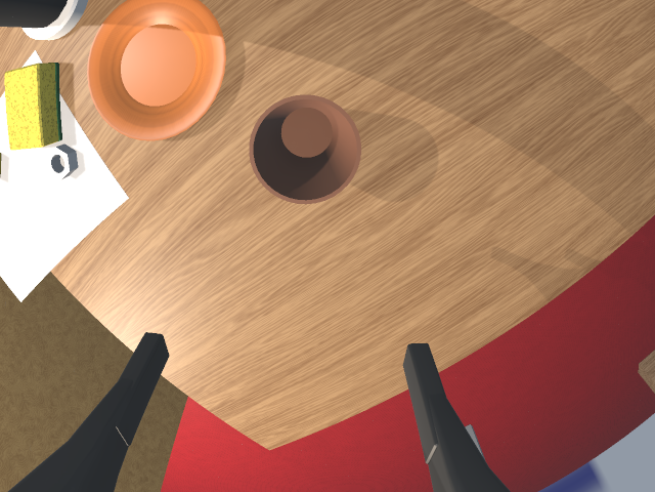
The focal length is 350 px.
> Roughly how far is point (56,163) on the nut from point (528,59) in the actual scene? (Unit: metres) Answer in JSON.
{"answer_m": 0.51}
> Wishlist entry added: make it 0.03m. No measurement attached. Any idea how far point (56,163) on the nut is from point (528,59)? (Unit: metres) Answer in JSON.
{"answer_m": 0.51}
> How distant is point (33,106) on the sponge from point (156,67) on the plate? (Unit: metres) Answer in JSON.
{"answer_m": 0.137}
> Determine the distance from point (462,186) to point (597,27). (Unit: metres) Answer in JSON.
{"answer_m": 0.261}
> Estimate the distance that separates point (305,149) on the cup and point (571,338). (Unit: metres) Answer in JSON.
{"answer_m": 2.018}
